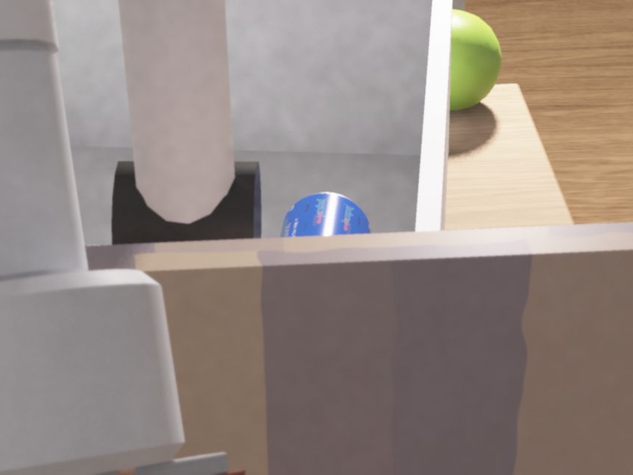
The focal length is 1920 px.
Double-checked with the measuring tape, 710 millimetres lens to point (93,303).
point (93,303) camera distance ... 710 millimetres.
